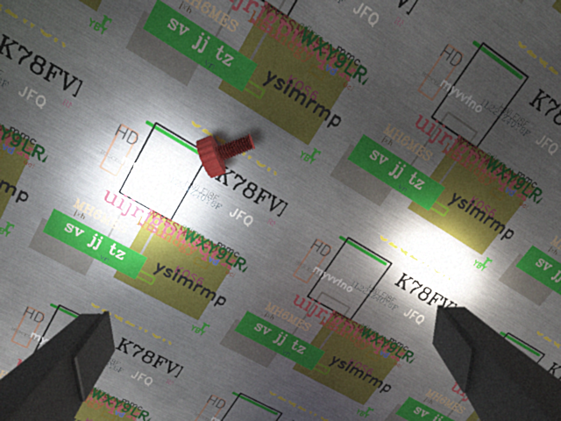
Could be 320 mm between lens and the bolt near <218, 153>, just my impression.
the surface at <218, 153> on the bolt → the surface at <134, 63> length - 88 mm
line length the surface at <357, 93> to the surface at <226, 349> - 237 mm
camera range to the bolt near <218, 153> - 274 mm
